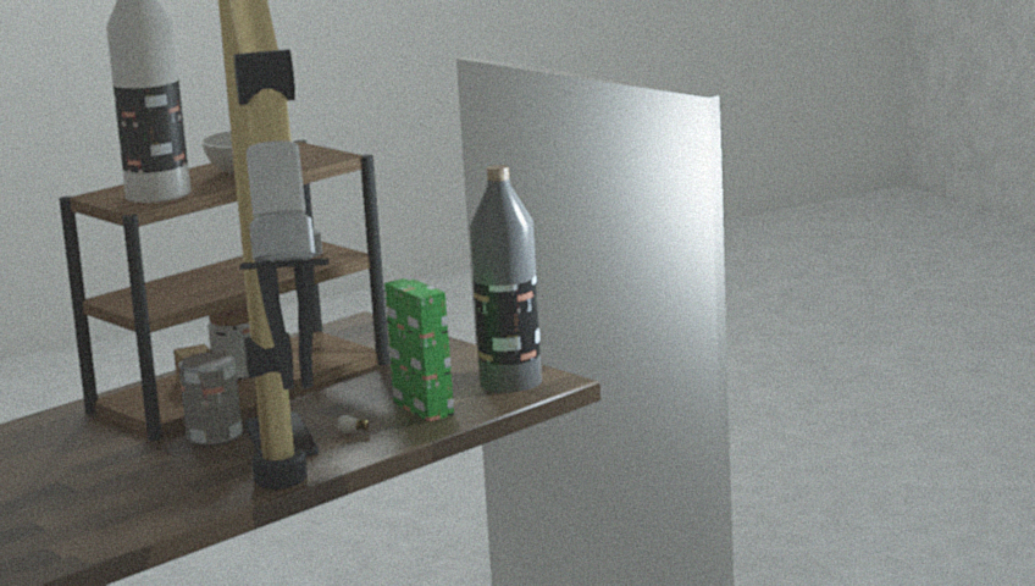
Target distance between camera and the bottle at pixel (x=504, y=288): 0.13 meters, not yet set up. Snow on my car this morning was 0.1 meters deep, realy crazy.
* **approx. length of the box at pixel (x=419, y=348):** 0.19 meters.
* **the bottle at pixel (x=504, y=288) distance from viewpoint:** 2.97 meters.
